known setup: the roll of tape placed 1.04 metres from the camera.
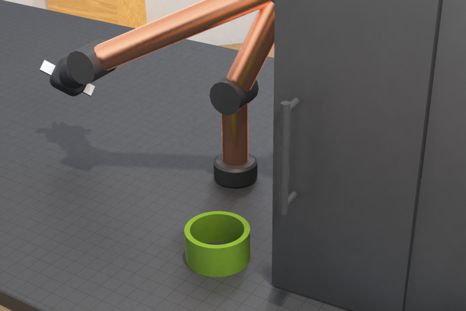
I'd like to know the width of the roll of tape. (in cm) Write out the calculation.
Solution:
Distance ≈ 104.0 cm (from the question)
Endpoints: (185, 244), (249, 244)
Apparent size = 249 - 185 = 64 px
Focal length ≈ 760 px
Physical size = distance × apparent size / focal length = 104.0 × 64 / 760 = 8.8 cm
